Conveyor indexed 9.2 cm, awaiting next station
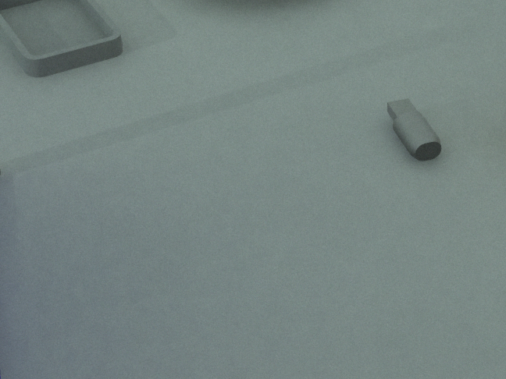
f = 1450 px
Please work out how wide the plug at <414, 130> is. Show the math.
Depth ≈ 82.0 cm
Edge pixels: (399, 138), (426, 120)
Span in the image = √((426 - 399)² + (138 - 120)²) = 32 px
True span = depth · span in the image / focal length = 82.0 · 32 / 1450 = 1.8 cm
